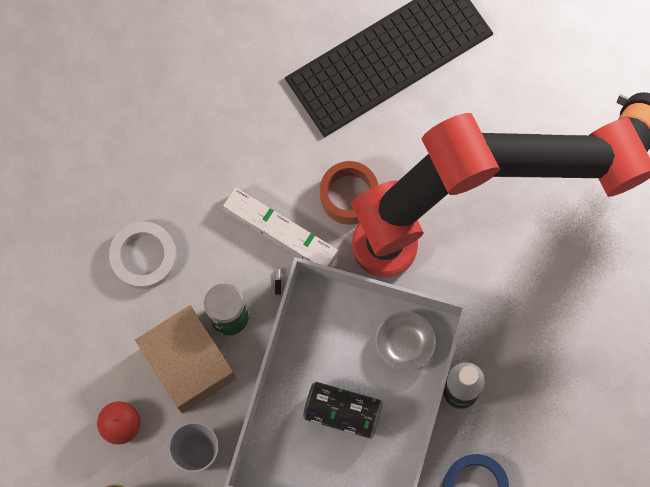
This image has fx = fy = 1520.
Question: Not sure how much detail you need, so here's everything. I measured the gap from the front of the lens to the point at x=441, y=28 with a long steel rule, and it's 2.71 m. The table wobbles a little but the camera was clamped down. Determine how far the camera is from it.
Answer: 2.71 m

